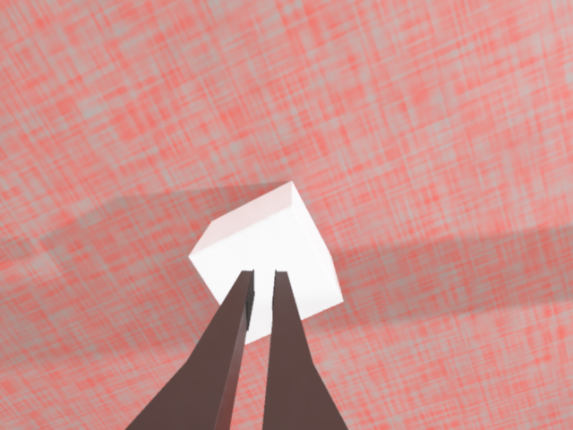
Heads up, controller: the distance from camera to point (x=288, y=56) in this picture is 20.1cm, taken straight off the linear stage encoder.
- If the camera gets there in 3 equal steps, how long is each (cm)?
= 6.7
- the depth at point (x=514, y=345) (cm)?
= 25.7
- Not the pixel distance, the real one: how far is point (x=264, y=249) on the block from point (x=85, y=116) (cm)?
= 13.9
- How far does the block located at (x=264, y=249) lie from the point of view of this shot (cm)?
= 17.3
